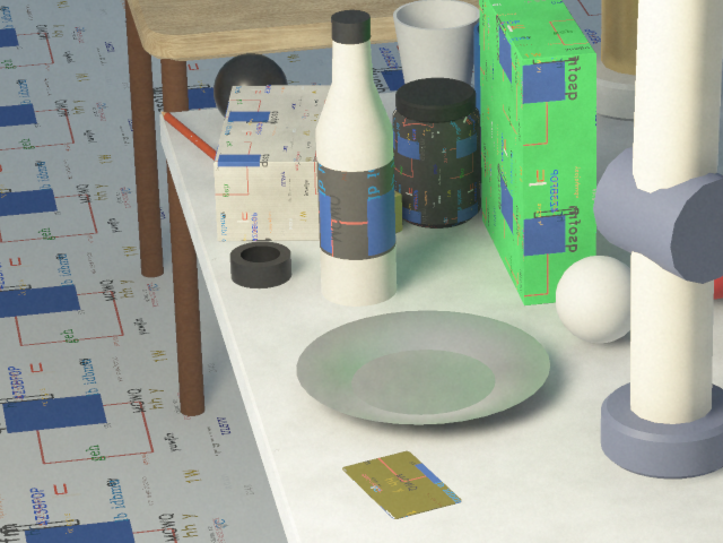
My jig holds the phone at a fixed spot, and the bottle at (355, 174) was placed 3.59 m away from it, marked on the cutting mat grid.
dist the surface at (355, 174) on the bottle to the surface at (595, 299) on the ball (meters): 0.3
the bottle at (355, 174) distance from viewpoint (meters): 3.59
